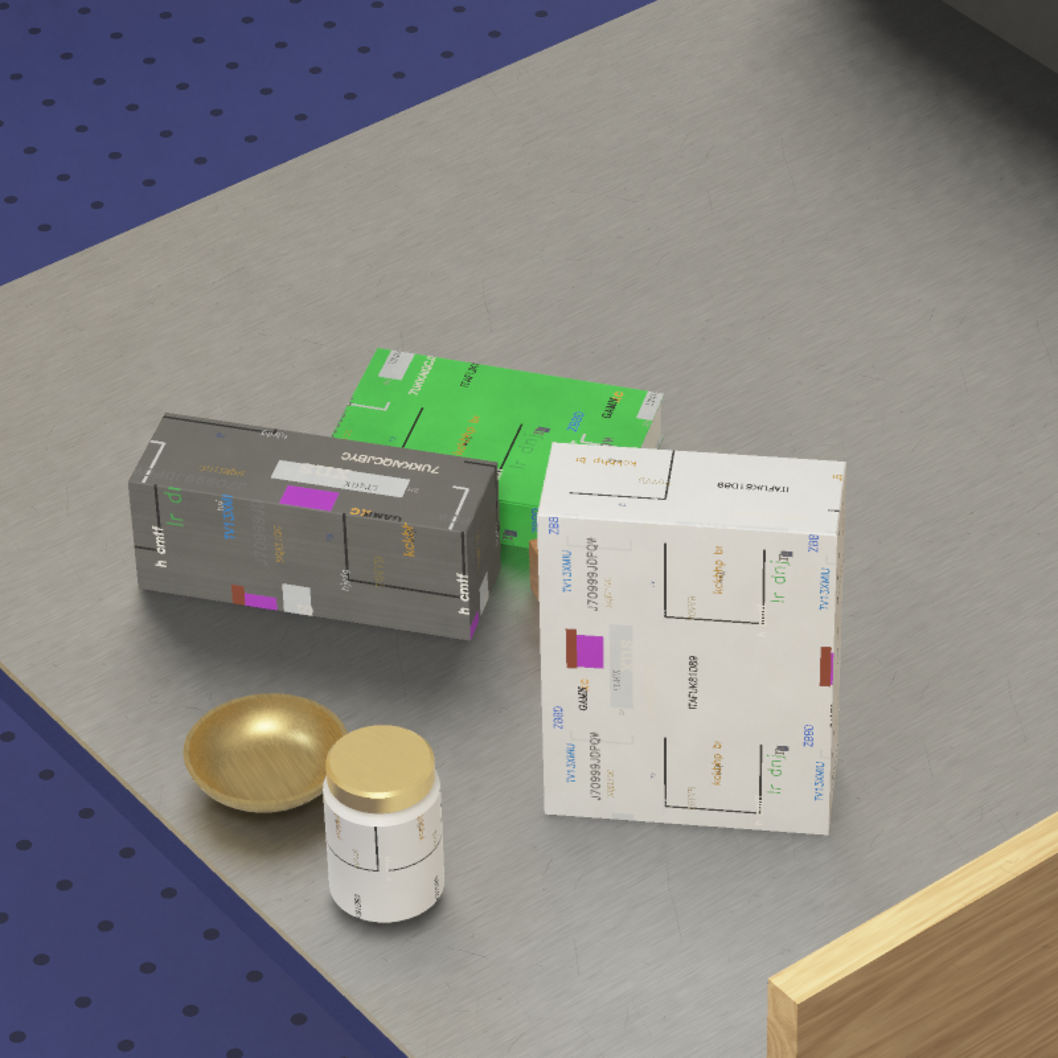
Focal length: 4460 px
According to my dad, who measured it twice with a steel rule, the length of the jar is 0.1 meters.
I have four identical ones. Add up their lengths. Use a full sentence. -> That would be 0.4 meters.
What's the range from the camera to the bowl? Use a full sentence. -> The depth of the bowl is 2.36 meters.
